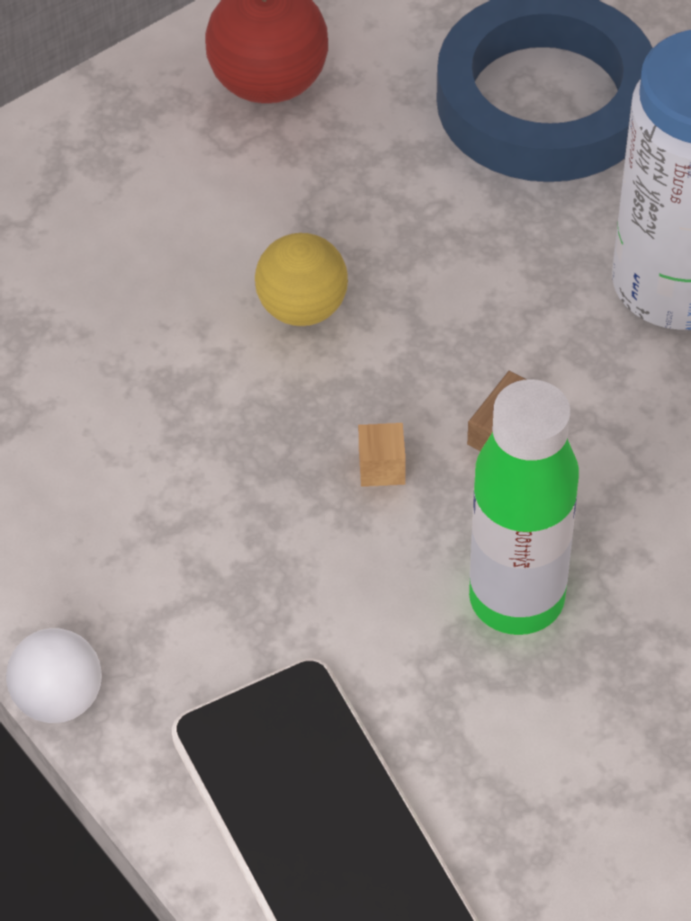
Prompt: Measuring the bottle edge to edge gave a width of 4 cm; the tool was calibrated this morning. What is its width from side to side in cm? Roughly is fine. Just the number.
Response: 4

